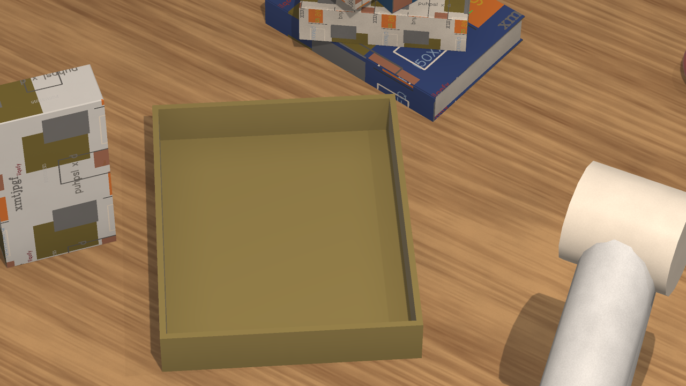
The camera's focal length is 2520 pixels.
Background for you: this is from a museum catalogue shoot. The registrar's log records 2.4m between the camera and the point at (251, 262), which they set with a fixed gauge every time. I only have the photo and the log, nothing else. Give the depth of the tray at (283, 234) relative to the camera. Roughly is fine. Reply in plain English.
It's 2.4m away.
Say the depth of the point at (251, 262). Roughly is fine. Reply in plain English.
2.4m.
